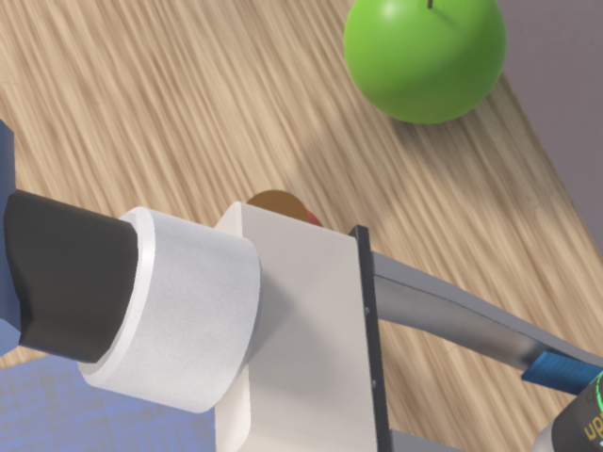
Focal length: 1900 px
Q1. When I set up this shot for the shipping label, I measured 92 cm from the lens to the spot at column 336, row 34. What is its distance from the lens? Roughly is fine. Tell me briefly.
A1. I'll go with the given 92 cm.

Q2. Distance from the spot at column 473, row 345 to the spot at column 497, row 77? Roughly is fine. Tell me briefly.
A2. 20 cm

